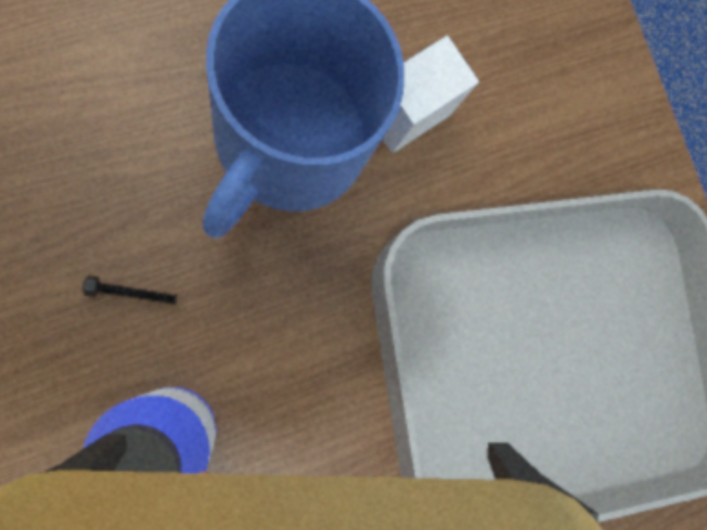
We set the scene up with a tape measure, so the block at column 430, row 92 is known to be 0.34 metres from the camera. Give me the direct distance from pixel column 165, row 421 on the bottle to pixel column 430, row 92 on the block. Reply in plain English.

Going straight from pixel column 165, row 421 on the bottle to pixel column 430, row 92 on the block covers 0.235 metres.

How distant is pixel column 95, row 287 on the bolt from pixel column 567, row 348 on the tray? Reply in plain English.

A string stretched from pixel column 567, row 348 on the tray to pixel column 95, row 287 on the bolt would measure 0.3 metres.

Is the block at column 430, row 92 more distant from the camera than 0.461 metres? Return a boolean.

false

